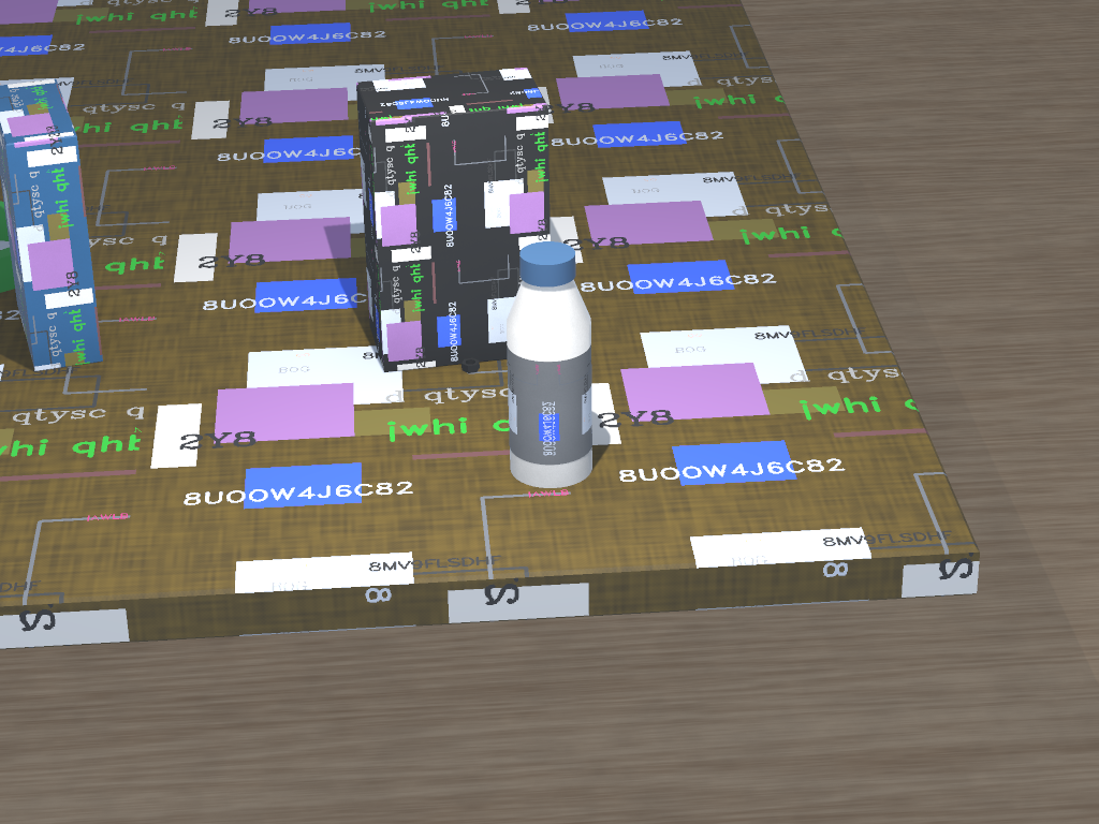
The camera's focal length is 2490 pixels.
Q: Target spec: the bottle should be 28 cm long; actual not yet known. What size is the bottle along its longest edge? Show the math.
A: Distance from the camera ≈ 136.1 cm
Opposite edges: (547, 241), (551, 487)
Span in pixels = √((551 − 547)² + (487 − 241)²) = 246 px
Actual span = distance from the camera × span in pixels / focal length = 136.1 × 246 / 2490 = 13.4 cm
